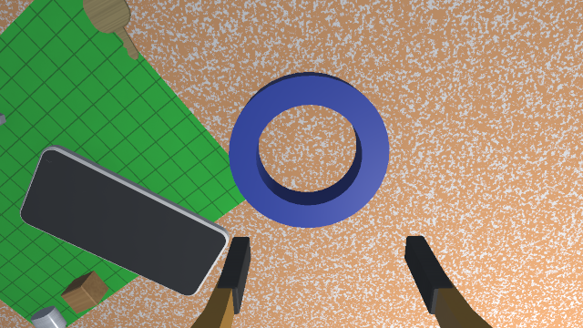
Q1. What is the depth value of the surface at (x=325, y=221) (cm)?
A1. Estimated at 27.5 centimeters.

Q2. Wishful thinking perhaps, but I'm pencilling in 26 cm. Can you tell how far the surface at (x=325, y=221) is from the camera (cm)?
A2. The surface at (x=325, y=221) sits about 27.5 centimeters away.

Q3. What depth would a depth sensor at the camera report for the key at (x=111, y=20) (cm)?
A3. About 24.5 centimeters.

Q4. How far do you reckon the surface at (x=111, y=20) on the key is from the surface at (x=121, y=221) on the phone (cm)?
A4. Somewhere around 15.3 centimeters.

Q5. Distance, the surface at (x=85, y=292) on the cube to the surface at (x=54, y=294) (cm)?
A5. Just about 5.3 centimeters.

